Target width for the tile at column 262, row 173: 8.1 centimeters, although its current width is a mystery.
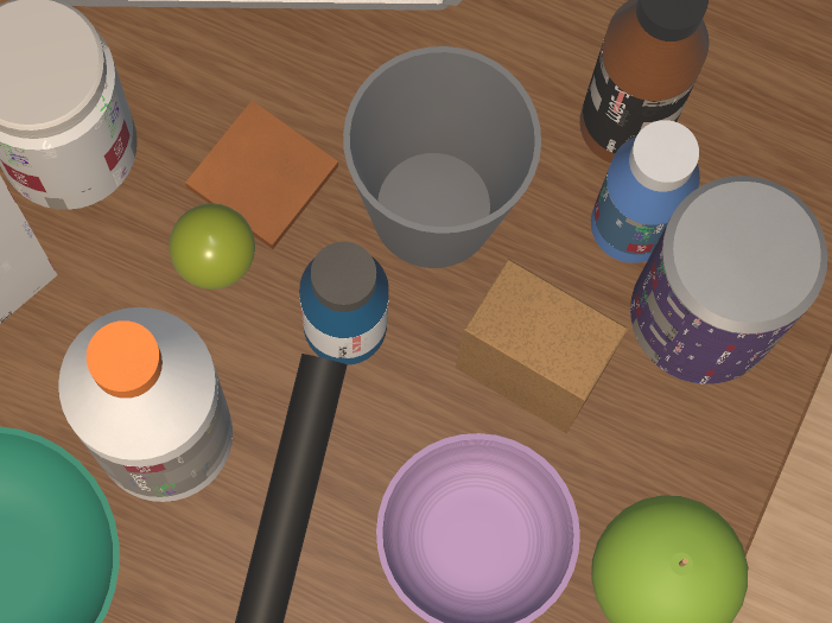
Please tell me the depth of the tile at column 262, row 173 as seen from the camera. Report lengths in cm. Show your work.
Real size ≈ 5.6 cm
Edges: (218, 141), (305, 206)
Apparent size = sqrt((305 - 218)^2 + (206 - 141)^2) = 109 px
Focal length ≈ 1840 px
Depth = focal length * real size / apparent size = 1840 * 5.6 / 109 = 94.5 cm
